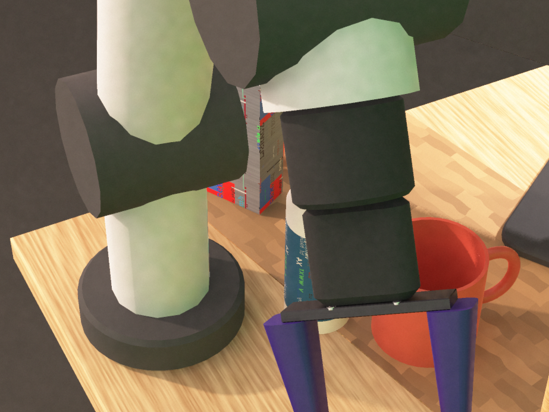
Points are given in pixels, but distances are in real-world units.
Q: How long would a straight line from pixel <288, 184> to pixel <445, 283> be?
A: The 3D distance between pixel <288, 184> and pixel <445, 283> comes to 196 mm.
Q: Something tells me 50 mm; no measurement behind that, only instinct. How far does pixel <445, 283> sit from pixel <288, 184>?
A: The vector from pixel <288, 184> to pixel <445, 283> has a length of 196 mm.
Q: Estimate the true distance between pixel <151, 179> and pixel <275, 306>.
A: The segment joining pixel <151, 179> and pixel <275, 306> has a length of 219 mm.
